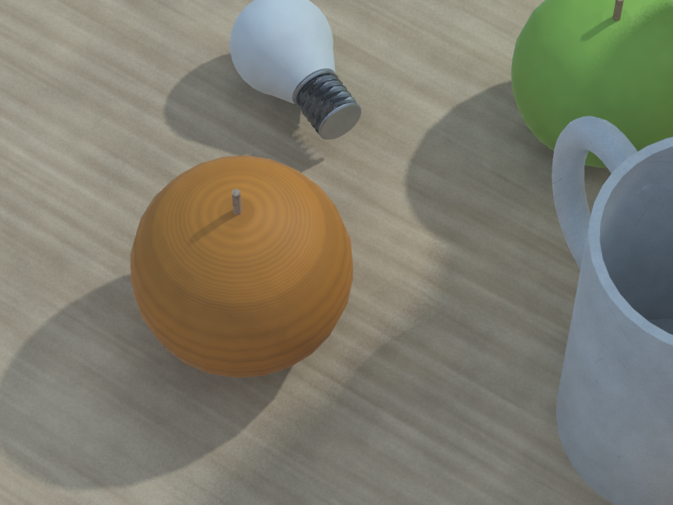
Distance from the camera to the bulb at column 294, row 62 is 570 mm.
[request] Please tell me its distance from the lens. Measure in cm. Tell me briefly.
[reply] 57 centimeters from the camera.
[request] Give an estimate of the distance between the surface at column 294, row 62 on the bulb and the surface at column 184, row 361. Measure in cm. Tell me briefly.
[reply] 9.2 centimeters
